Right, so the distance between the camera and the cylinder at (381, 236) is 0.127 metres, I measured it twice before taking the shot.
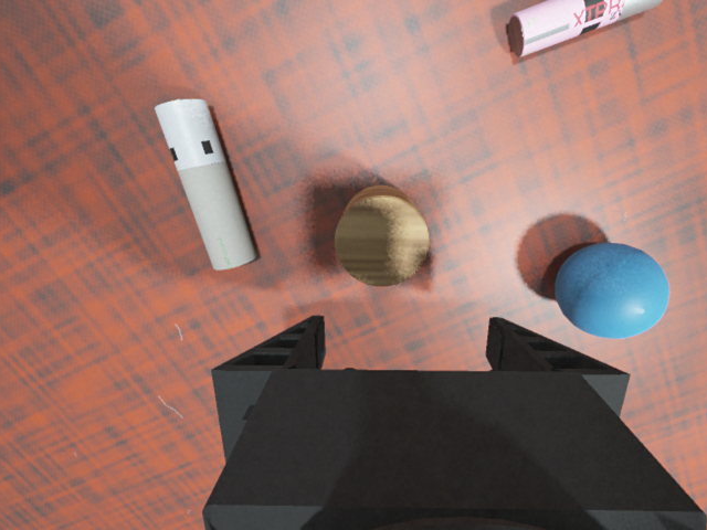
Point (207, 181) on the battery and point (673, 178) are 0.195 metres apart.
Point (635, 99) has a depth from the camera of 0.137 metres.
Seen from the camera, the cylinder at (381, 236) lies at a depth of 0.127 metres.
